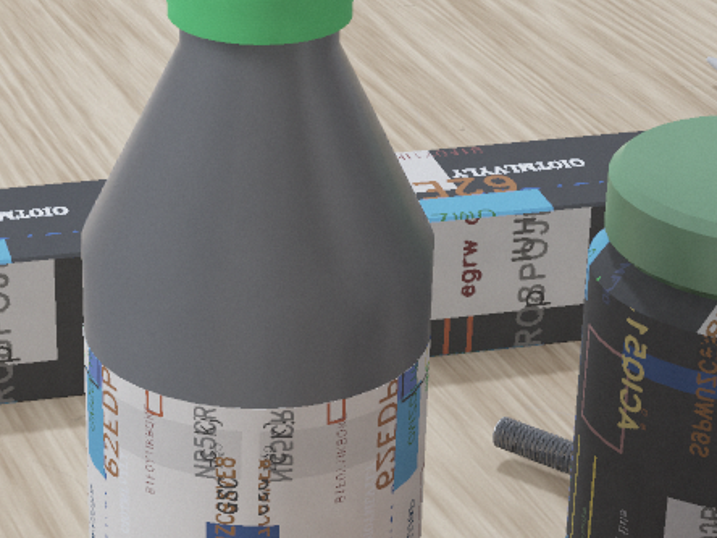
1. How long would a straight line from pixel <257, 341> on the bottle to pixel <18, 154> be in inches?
Around 14.6 inches.
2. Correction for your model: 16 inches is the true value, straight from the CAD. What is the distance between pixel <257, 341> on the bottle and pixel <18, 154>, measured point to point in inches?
Straight line: 16 inches.
